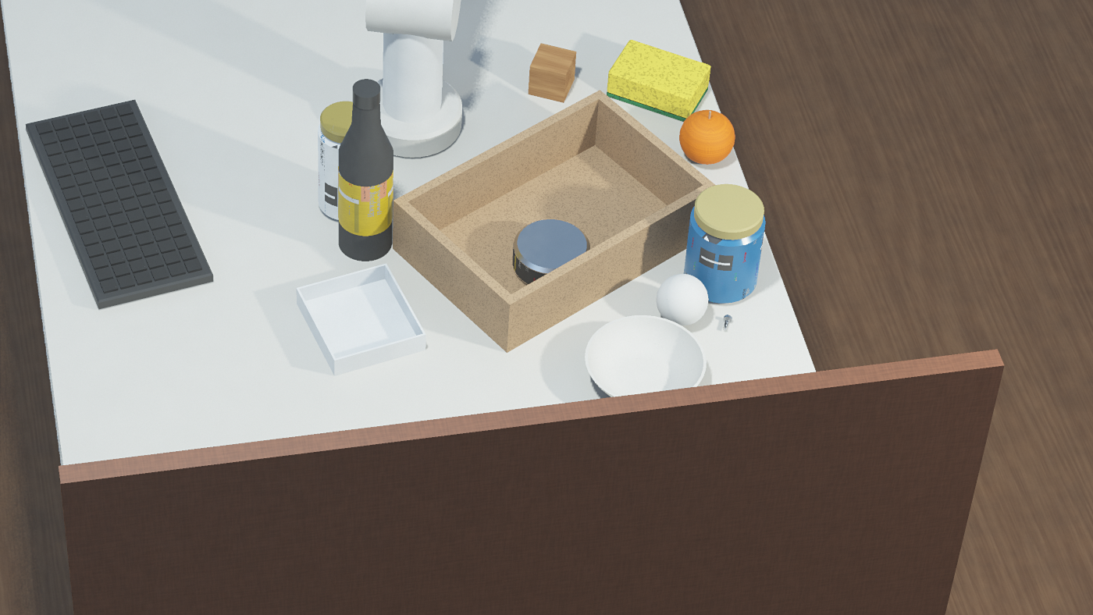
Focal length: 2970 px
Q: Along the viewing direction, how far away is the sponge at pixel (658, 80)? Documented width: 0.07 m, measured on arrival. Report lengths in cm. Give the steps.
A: Physical size = 7.0 cm, as given
Opposite edges: (648, 109), (667, 51)
Size in pixels = √((667 - 648)² + (109 - 51)²) = 61 px
Depth = focal length × physical size / size in pixels = 2970 × 7.0 / 61 = 340.8 cm
